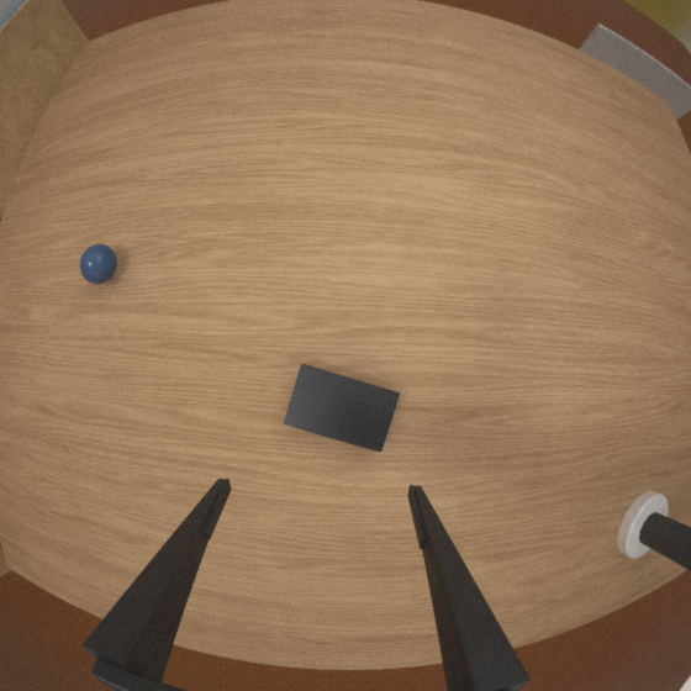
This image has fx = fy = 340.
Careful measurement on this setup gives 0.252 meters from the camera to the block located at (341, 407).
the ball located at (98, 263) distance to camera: 0.244 meters
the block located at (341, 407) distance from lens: 0.252 meters
